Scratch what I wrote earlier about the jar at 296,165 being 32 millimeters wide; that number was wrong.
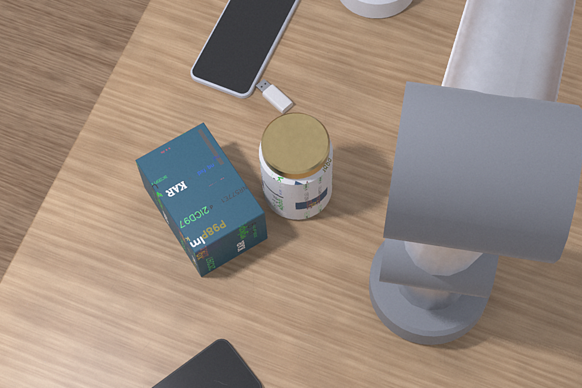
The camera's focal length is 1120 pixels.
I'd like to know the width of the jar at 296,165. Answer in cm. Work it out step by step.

Depth ≈ 106.0 cm
Endpoints: (260, 166), (332, 166)
Span in the image = 332 - 260 = 72 px
Physical span = depth · span in the image / focal length = 106.0 · 72 / 1120 = 6.8 cm
